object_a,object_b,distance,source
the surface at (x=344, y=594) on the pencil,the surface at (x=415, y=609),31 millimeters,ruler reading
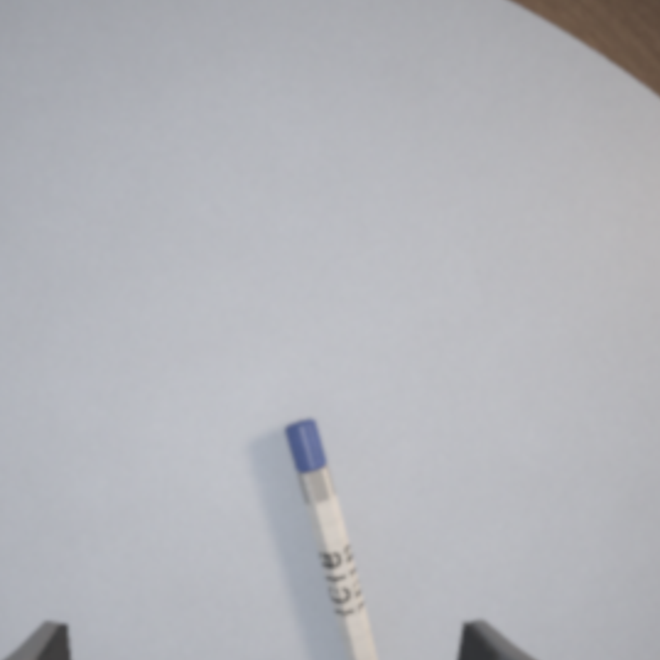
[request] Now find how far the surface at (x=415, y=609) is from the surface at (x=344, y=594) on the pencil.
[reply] 31 millimeters.
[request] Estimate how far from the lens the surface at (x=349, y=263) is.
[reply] 176 millimeters.
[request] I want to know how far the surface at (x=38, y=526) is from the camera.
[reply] 149 millimeters.
